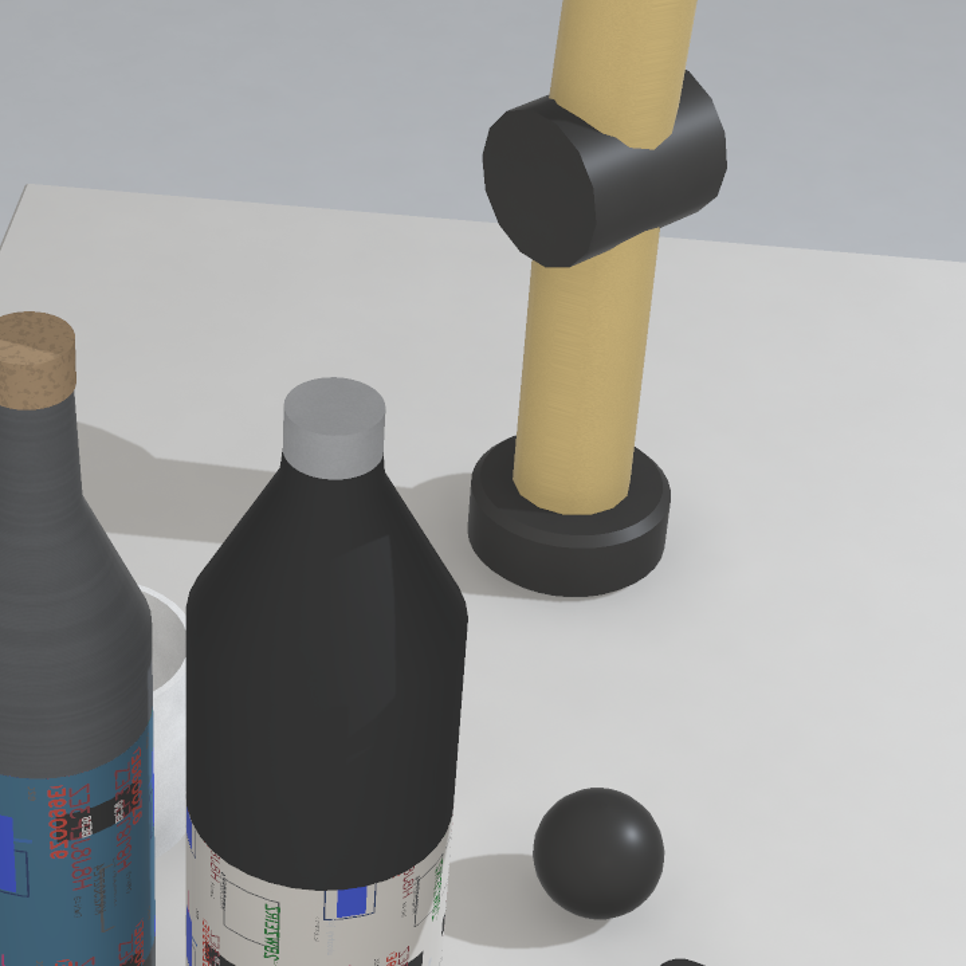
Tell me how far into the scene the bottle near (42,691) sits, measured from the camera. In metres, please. roughly 0.896 metres
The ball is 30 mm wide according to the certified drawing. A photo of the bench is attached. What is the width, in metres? 0.03 metres
